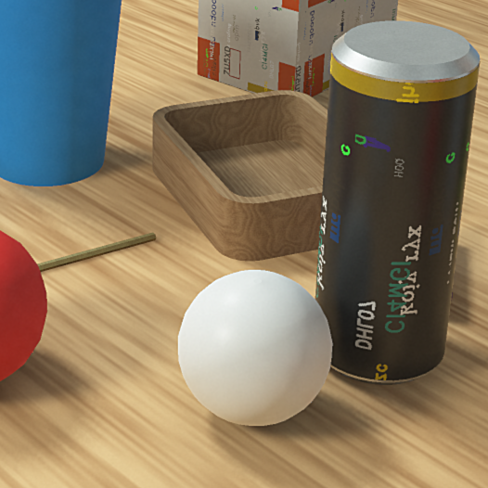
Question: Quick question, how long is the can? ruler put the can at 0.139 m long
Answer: 0.139 m

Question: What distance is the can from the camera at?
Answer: 0.461 m

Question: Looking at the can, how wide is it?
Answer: 0.052 m

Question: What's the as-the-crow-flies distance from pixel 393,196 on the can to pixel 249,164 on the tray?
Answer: 0.212 m

